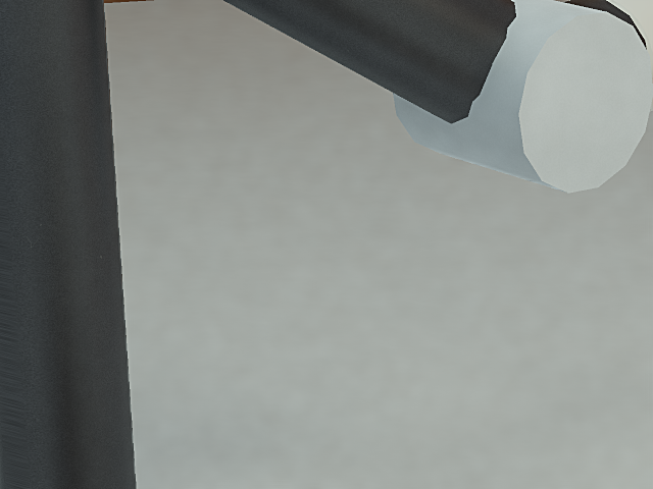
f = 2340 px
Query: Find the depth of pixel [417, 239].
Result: 226.3 cm.
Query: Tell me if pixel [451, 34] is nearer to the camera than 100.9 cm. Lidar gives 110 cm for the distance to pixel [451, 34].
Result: No.
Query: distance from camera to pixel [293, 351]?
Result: 192 cm.
